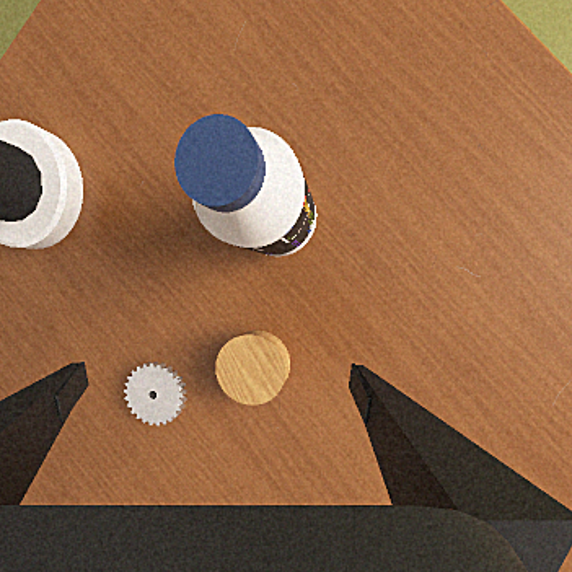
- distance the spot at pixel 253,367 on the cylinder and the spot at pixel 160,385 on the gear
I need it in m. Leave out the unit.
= 0.078
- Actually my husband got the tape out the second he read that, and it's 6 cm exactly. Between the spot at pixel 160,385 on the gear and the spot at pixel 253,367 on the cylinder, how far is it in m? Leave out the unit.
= 0.06
